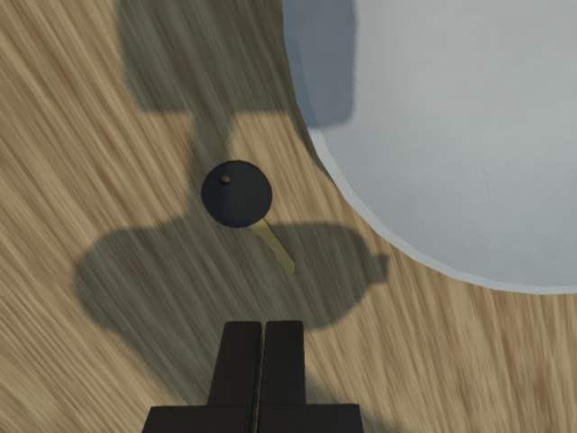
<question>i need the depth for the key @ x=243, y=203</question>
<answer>Approx. 15.5 cm</answer>
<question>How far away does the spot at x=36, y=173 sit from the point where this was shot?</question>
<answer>Approx. 15.3 cm</answer>
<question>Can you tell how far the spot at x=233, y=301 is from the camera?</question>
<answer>Approx. 18.1 cm</answer>
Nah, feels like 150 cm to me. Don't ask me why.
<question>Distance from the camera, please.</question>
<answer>Approx. 18.1 cm</answer>
